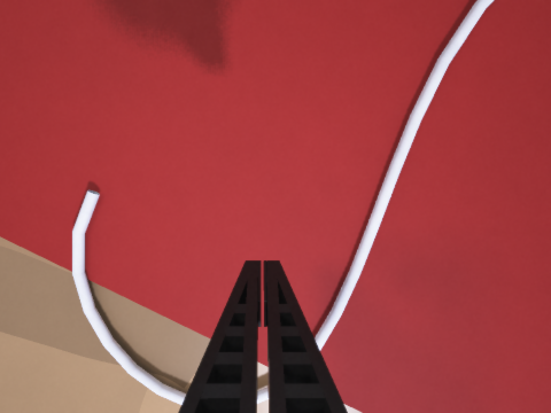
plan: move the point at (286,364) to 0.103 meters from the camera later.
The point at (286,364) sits 0.075 meters from the camera.
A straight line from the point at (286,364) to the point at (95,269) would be 0.173 meters long.
